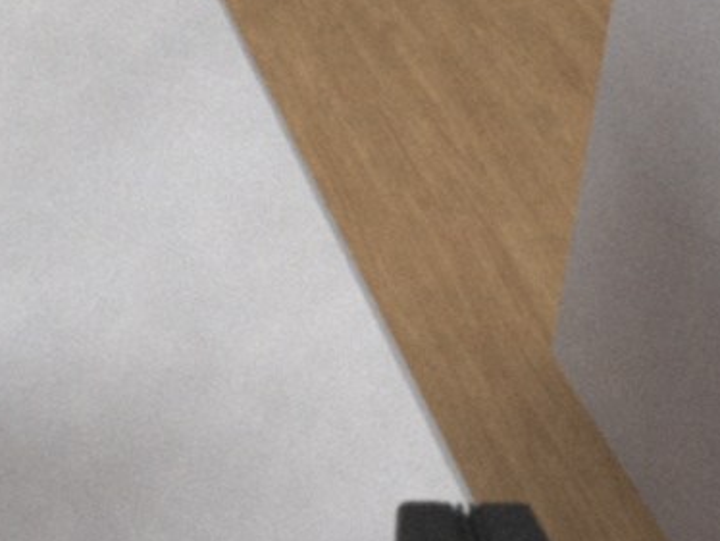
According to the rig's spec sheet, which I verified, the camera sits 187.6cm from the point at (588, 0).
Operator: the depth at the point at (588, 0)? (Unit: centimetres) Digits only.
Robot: 187.6
